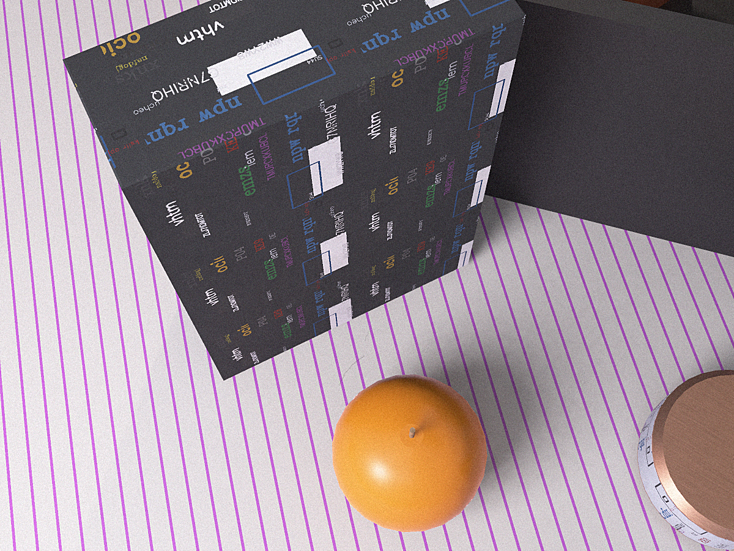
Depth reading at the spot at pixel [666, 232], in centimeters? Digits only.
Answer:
51.6
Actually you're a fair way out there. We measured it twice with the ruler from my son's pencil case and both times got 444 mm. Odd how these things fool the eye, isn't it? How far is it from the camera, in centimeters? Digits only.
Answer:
44.4
